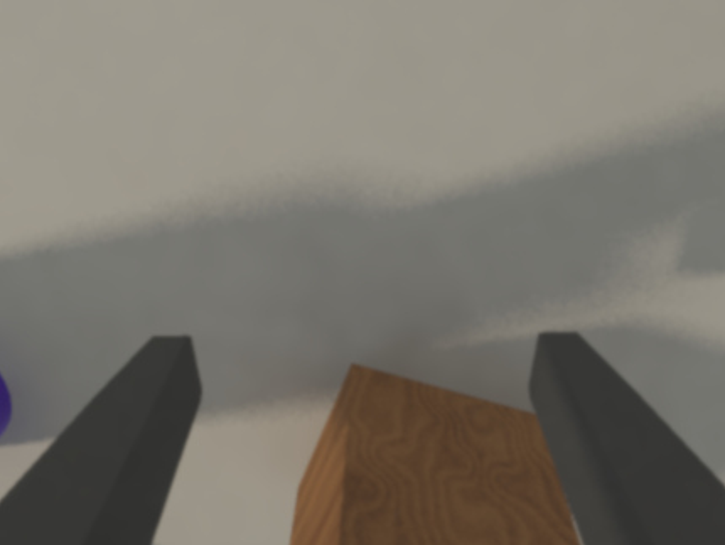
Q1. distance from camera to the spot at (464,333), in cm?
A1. I'd estimate 14.2 centimetres.

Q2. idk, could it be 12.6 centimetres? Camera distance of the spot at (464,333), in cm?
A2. 14.2 centimetres, roughly.

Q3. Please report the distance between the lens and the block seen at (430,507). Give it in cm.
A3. Depth: 11.8 centimetres.

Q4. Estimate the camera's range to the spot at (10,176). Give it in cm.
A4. About 12.3 centimetres from the camera.

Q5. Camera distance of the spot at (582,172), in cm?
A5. Looks like 11.8 centimetres.

